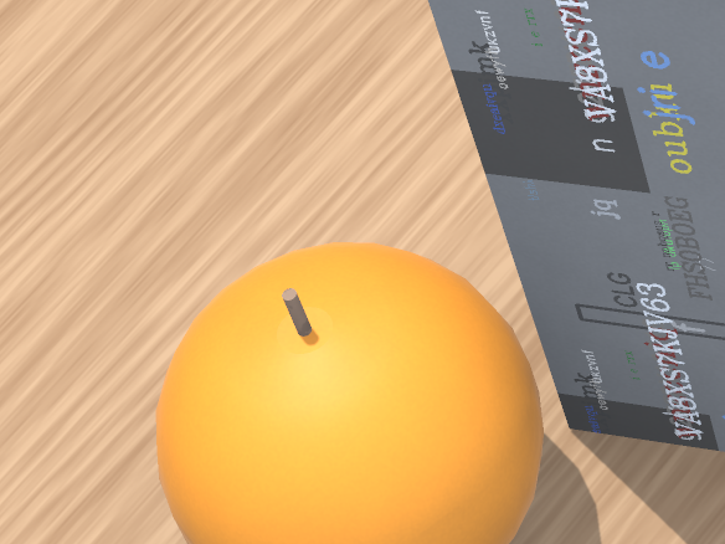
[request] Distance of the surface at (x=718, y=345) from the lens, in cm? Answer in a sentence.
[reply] It's 53 cm away.
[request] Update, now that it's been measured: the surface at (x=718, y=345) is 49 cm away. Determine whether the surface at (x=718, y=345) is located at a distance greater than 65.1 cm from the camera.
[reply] no
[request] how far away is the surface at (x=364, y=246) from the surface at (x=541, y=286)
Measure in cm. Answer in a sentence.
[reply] It comes to 2.9 cm.
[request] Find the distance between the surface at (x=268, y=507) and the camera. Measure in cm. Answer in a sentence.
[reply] The depth is 47.3 cm.
